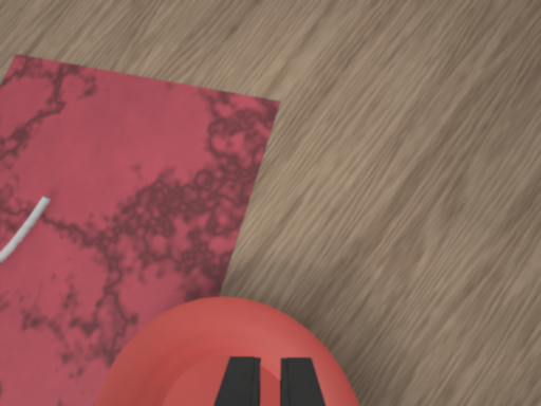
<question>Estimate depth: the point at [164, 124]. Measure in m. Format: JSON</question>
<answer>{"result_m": 0.237}</answer>
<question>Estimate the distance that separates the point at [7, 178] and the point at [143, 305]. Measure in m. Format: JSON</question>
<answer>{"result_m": 0.147}</answer>
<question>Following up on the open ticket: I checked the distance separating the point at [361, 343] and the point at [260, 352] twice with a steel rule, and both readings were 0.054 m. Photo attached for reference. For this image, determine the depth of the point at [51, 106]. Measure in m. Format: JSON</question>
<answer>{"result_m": 0.258}</answer>
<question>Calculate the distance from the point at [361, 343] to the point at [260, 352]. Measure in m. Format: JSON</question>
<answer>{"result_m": 0.054}</answer>
